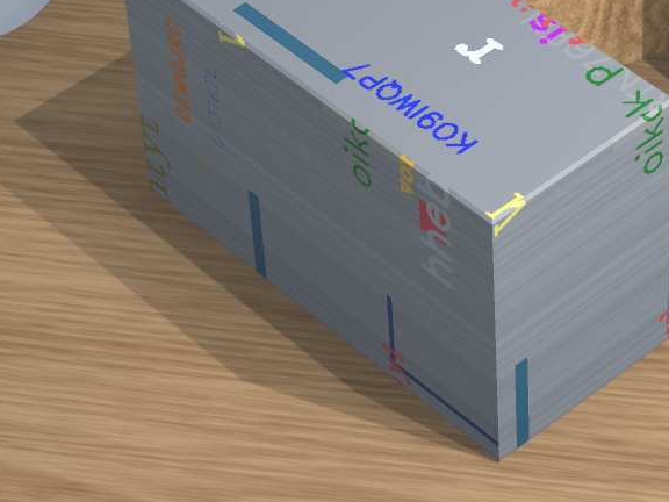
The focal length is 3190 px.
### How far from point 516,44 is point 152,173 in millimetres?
About 119 mm, straight-line.

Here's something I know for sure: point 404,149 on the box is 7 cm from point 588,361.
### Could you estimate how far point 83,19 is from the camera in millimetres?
784 mm.

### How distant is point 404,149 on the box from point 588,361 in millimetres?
Straight line: 70 mm.

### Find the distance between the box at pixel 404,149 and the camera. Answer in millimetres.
It's 640 mm away.

